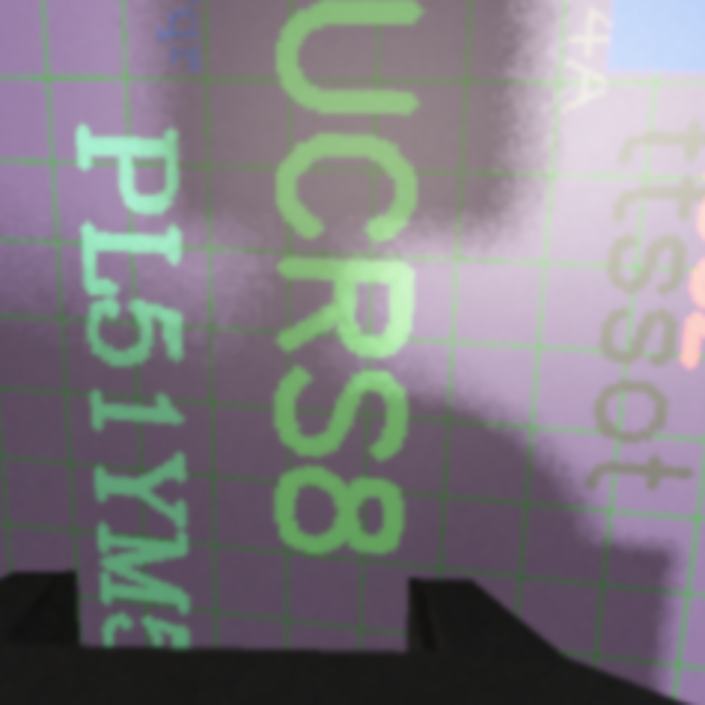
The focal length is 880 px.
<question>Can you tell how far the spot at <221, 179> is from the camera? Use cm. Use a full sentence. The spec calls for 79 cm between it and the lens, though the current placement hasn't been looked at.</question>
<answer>The camera is separated from the spot at <221, 179> by 10.9 cm.</answer>
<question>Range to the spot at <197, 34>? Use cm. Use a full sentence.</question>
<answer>In camera coordinates, the spot at <197, 34> has a depth of 10.5 cm.</answer>
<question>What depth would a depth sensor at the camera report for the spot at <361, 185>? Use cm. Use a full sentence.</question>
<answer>The spot at <361, 185> has a depth from the camera of 10.7 cm.</answer>
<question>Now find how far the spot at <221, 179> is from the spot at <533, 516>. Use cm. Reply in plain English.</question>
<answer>Straight-line distance, the spot at <533, 516> to the spot at <221, 179>: 5.9 cm.</answer>
